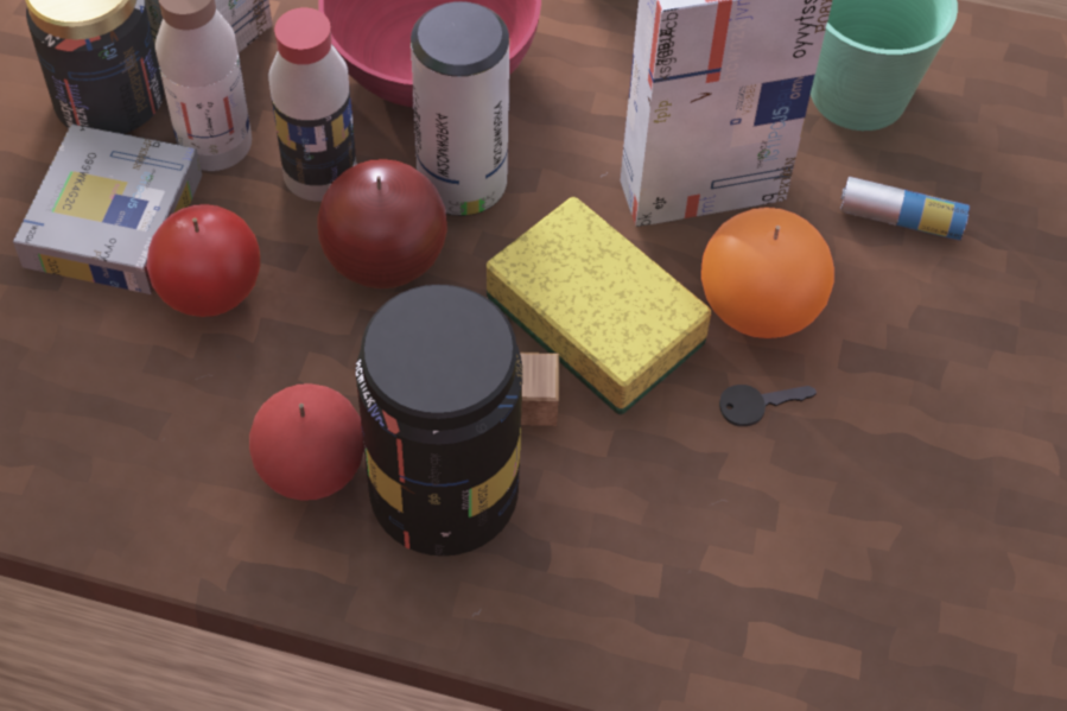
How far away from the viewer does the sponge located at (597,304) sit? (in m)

0.946

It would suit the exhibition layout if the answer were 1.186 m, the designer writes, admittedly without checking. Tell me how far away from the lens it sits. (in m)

0.946

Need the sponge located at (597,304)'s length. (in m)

0.112

